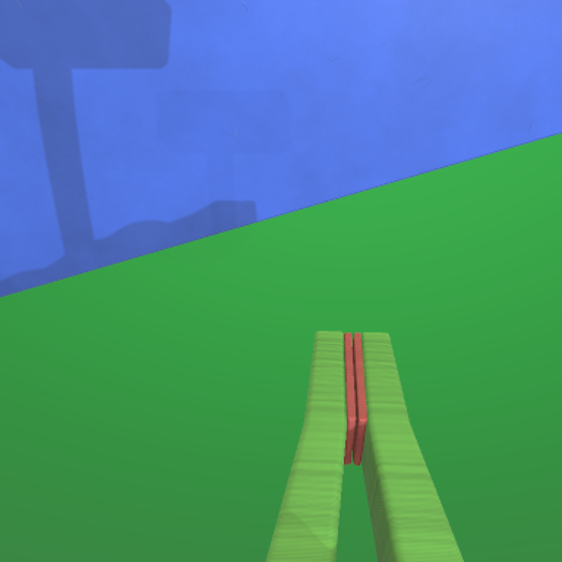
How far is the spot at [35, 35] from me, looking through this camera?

0.233m

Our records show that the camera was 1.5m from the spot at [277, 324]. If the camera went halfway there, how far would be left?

0.75m

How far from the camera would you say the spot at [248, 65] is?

0.226m

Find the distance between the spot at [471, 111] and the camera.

0.231m

